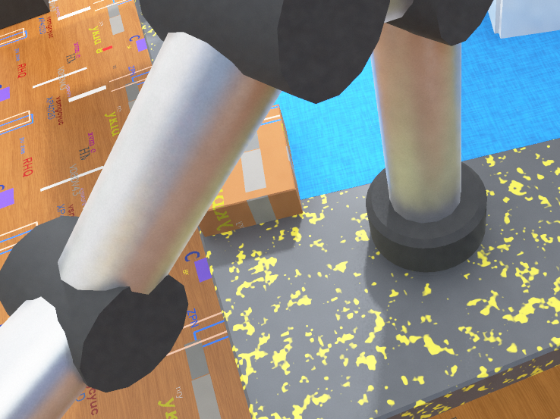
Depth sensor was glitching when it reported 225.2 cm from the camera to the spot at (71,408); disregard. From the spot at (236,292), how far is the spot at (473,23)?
23.1 cm
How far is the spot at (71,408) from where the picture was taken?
108.7 cm
